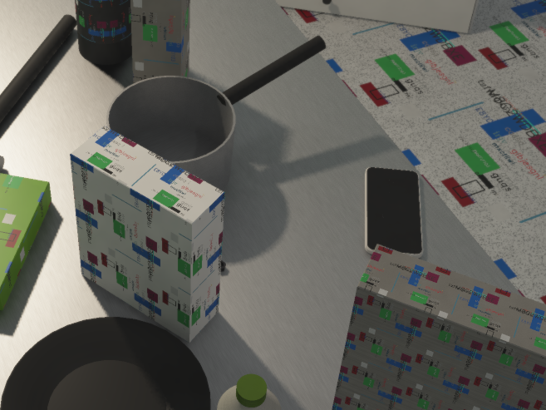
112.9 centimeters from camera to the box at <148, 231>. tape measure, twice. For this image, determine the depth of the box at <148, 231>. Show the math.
Depth ≈ 112.9 cm, as given
No estimate is needed, so the answer is 112.9 cm.
